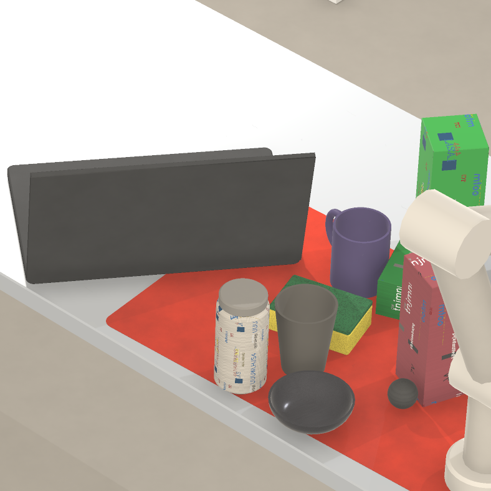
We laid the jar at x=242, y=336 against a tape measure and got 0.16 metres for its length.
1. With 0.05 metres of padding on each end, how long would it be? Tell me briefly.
Going by the figure you gave, it's 0.26 metres.
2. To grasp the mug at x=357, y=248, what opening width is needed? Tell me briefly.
0.08 metres wide.
